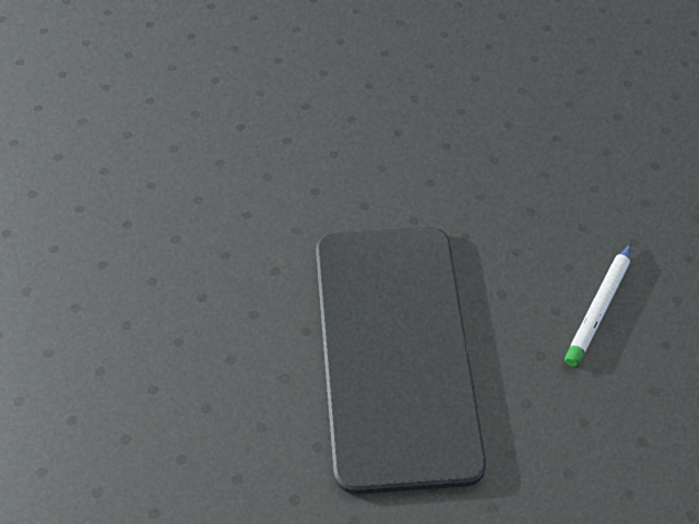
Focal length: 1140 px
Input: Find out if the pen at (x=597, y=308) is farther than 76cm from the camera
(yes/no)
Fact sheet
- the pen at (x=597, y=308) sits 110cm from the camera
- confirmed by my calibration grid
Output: yes
